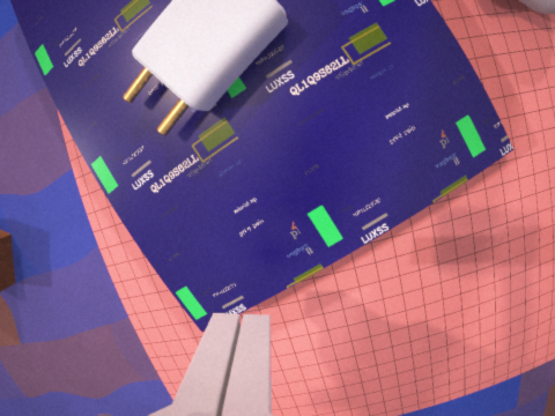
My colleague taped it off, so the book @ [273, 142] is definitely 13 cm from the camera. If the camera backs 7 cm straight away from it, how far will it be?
20 cm
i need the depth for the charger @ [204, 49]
about 10.4 cm
